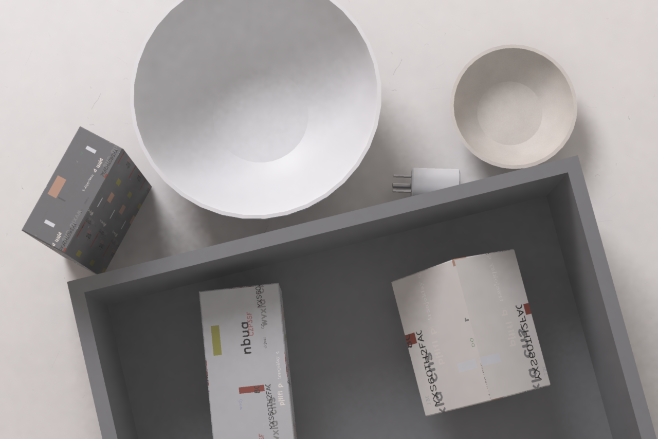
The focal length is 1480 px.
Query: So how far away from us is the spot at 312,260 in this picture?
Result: 48.9 inches
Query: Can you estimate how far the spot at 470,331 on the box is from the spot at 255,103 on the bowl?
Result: 11 inches
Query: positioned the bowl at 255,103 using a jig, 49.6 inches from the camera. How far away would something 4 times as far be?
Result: 198.4 inches
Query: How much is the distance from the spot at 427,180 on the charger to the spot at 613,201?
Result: 6.4 inches
